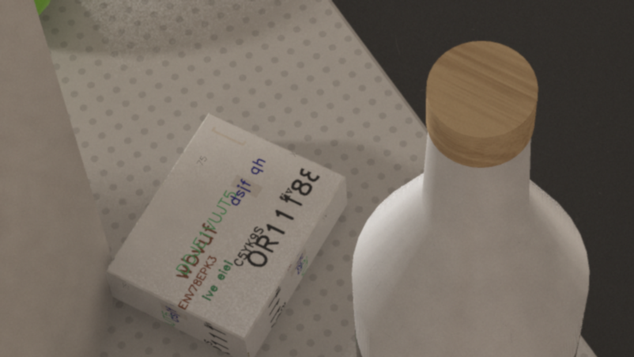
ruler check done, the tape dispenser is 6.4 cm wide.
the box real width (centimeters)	7
